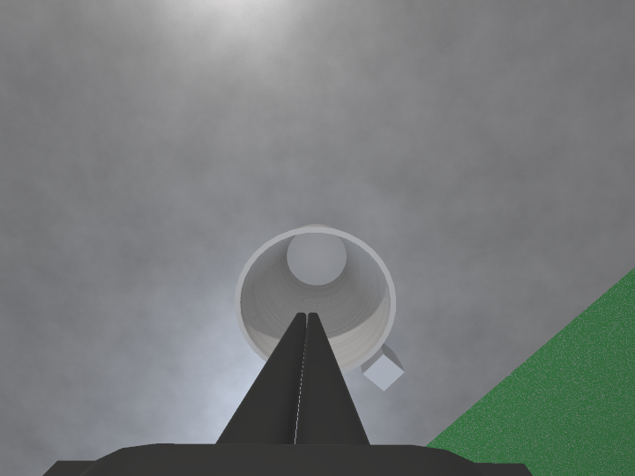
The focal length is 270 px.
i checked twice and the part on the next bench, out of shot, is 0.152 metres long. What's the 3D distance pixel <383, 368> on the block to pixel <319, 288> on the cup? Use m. 0.093 metres
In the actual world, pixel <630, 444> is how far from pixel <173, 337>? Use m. 2.343 metres
